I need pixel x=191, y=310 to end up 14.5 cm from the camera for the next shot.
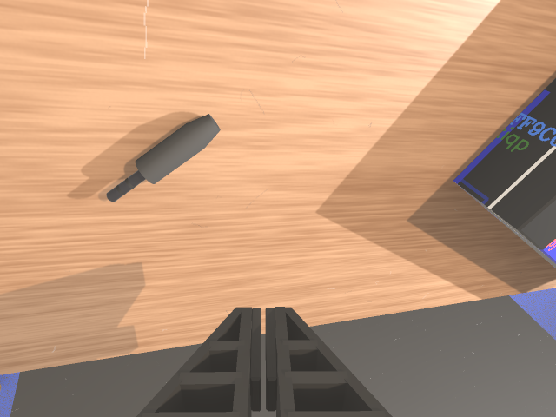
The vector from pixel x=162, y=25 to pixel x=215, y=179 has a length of 4.9 cm.
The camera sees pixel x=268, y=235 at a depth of 14.9 cm.
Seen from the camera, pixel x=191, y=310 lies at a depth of 16 cm.
